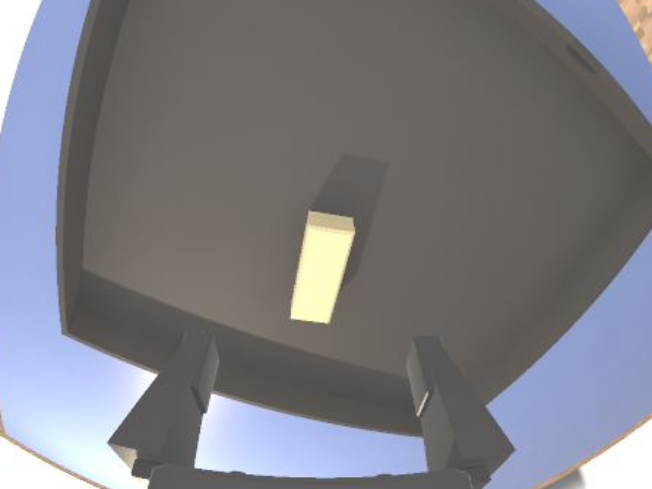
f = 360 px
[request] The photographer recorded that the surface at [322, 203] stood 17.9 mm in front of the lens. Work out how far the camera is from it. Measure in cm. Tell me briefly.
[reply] It looks closer to 17.9 cm, so I'd double-check that 17.9 mm.
